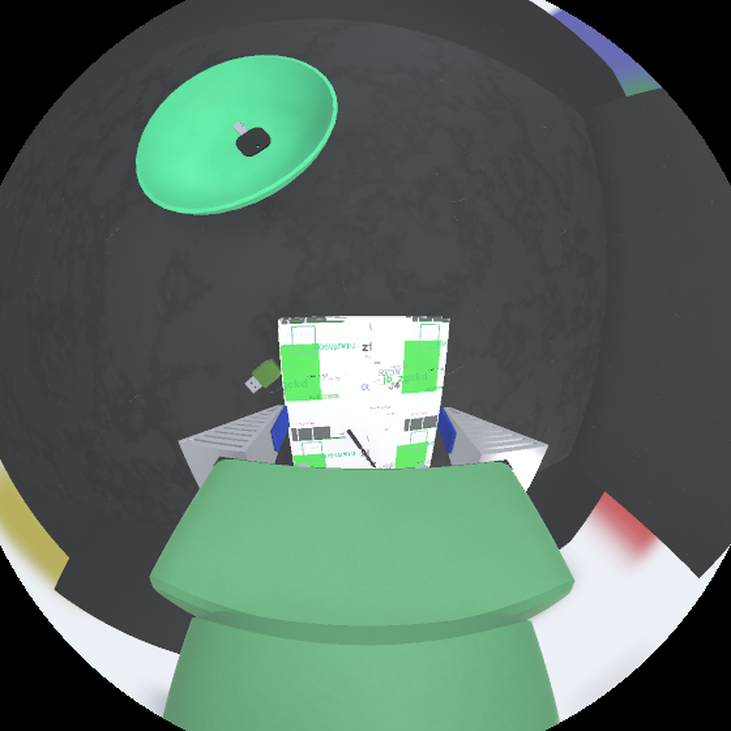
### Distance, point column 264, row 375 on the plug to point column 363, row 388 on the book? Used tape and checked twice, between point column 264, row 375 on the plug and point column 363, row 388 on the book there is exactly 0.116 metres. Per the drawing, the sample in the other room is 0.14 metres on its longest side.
According to the information above, 0.116 metres.

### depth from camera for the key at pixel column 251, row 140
The depth is 0.185 metres.

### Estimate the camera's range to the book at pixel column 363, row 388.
The depth is 0.292 metres.

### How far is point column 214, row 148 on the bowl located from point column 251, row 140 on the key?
0.048 metres

